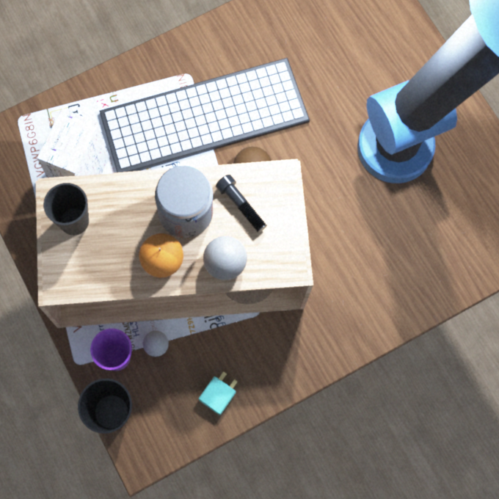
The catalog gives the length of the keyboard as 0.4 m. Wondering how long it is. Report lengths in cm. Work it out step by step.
True size ≈ 40.0 cm (as stated)
Answer: 40.0 cm
